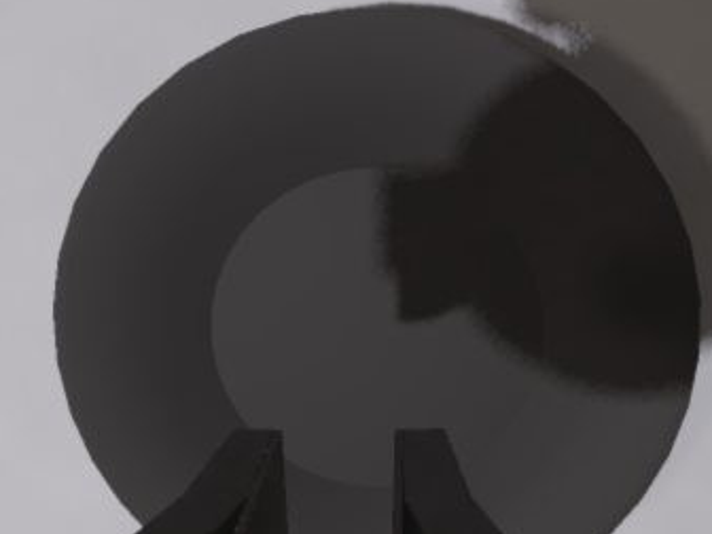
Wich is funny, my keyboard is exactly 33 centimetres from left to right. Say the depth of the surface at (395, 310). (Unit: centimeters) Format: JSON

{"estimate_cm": 18.8}

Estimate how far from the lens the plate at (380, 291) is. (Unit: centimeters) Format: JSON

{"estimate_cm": 18.8}

